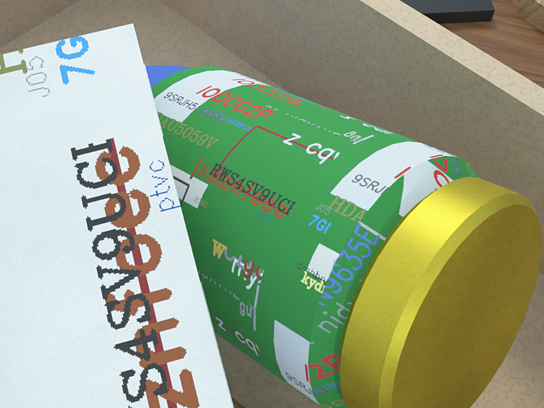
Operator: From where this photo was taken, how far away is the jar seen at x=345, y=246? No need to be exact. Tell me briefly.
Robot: The jar seen at x=345, y=246 sits about 0.17 m away.
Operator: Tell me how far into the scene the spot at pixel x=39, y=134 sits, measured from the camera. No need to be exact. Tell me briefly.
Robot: 0.19 m.
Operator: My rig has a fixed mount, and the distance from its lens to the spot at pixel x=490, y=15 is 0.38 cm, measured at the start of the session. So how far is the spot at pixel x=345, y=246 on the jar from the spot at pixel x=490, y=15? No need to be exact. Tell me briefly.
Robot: Straight line: 0.25 m.
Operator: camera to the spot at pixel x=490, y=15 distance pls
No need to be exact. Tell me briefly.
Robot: That 0.38 cm doesn't fit this picture. I'd estimate 0.38 m.
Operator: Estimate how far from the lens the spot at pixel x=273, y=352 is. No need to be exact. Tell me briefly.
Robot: Somewhere near 0.18 m.
